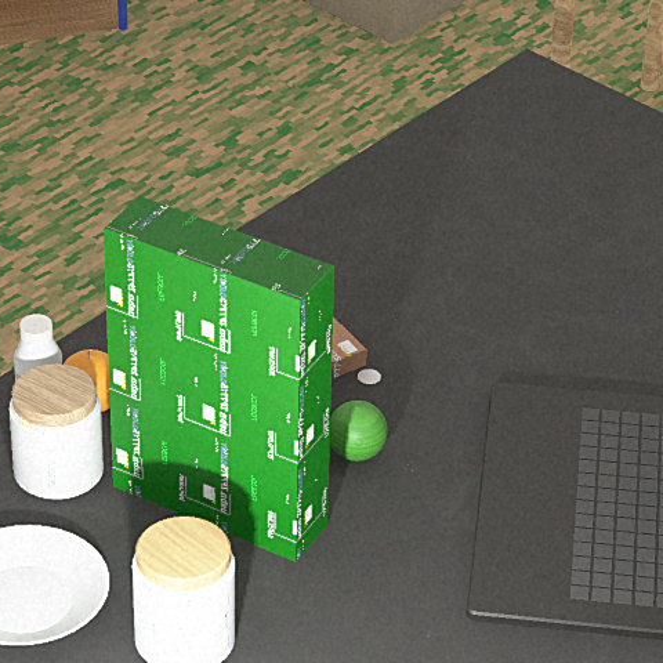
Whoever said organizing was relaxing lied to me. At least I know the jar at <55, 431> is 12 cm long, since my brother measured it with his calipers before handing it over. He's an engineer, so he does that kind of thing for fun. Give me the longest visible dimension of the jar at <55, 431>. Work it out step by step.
Actual size ≈ 12.0 cm (from the question)
So the length is 12.0 cm.
